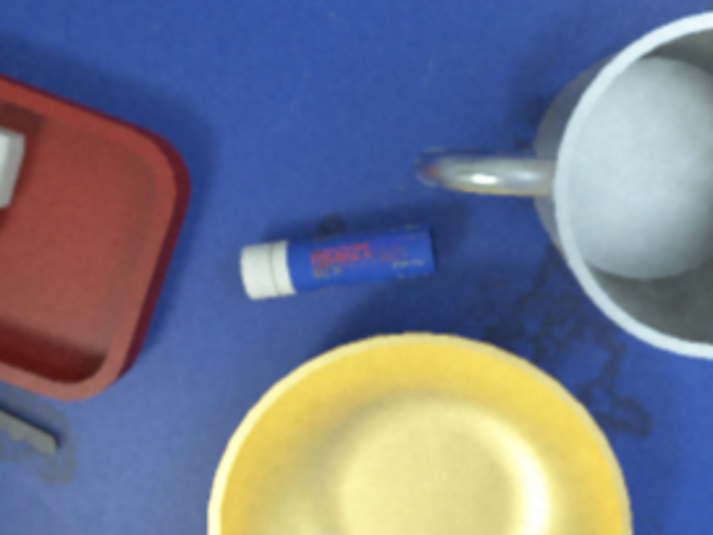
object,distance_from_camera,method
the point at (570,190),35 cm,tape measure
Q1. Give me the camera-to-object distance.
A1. In camera coordinates, the point at (570,190) has a depth of 35 cm.

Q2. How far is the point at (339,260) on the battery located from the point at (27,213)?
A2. A string stretched from the point at (339,260) on the battery to the point at (27,213) would measure 13.2 cm.

